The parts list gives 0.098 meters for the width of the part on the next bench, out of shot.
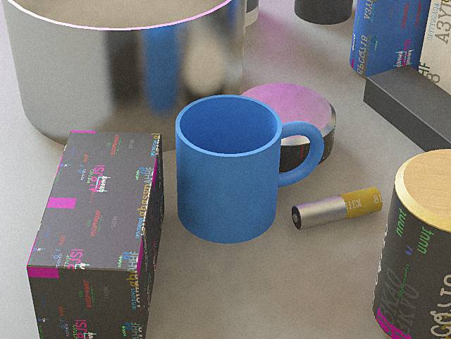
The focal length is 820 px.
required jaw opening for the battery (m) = 0.017
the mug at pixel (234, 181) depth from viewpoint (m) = 0.544
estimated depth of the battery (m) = 0.587
